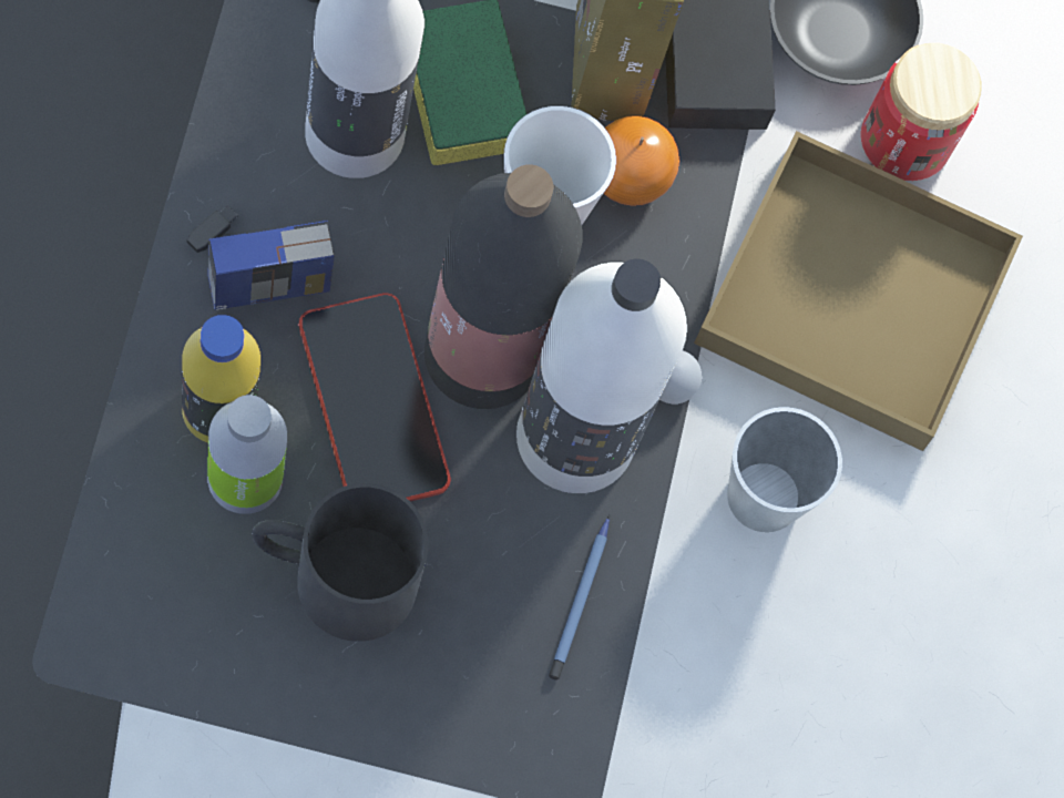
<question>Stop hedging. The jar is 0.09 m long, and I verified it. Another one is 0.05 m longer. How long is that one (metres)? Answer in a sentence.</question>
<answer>It works out to 0.14 m.</answer>
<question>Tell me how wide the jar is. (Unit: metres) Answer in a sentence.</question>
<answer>The jar has a width of 0.06 m.</answer>
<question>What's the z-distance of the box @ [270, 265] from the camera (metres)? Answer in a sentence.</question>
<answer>Measured from the camera, the box @ [270, 265] is 1.71 m away.</answer>
